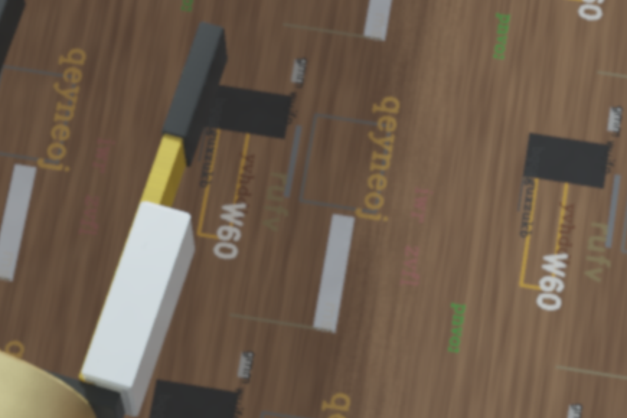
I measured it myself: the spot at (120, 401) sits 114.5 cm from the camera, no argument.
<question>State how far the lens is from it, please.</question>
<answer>The camera is 114.5 cm from the spot at (120, 401).</answer>
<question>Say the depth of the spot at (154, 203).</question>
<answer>It's 116.7 cm away.</answer>
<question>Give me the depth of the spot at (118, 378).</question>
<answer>The depth is 113.7 cm.</answer>
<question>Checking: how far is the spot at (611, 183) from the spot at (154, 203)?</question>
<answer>Straight line: 143.4 cm.</answer>
